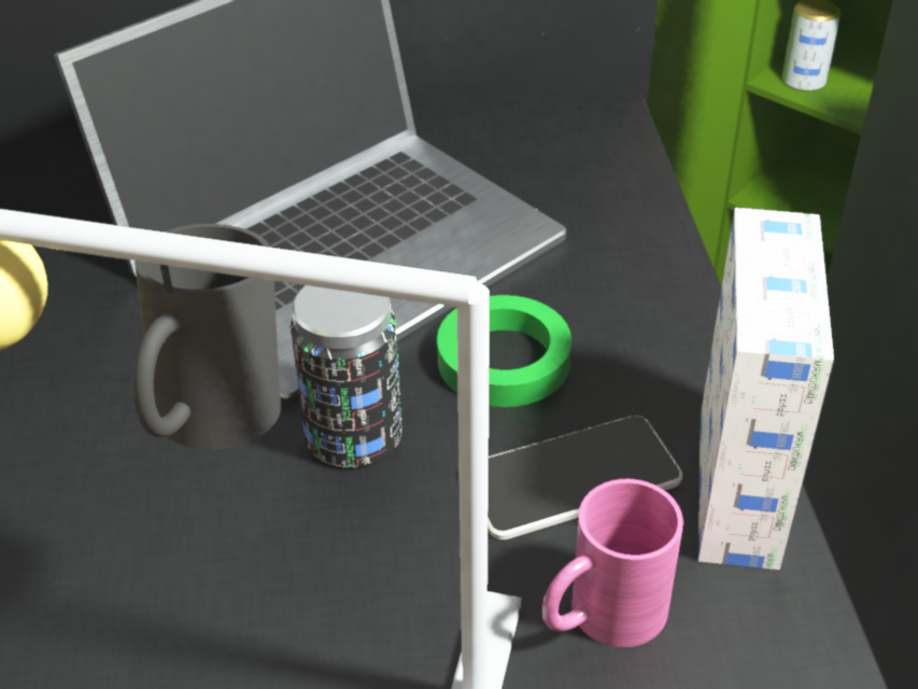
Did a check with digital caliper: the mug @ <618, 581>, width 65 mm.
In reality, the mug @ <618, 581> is 65 mm wide.
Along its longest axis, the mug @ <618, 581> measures 110 mm.
